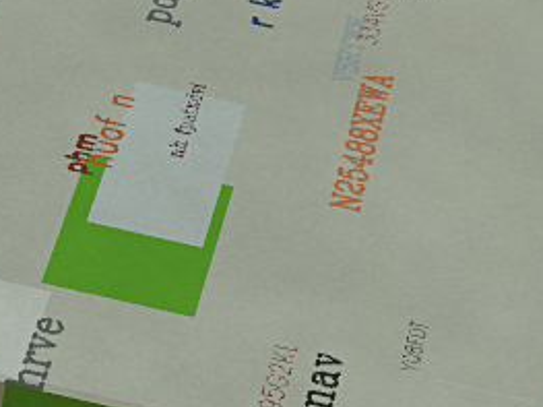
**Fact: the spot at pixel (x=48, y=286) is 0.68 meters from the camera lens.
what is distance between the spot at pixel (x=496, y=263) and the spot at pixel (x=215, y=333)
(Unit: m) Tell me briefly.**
The spot at pixel (x=496, y=263) and the spot at pixel (x=215, y=333) are 0.06 meters apart.

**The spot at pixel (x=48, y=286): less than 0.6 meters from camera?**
No

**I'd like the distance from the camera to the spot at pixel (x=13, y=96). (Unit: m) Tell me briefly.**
The depth of the spot at pixel (x=13, y=96) is 0.73 meters.

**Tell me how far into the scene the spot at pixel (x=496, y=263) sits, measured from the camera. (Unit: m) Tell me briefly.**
Relative to the camera, the spot at pixel (x=496, y=263) sits at a depth of 0.71 meters.

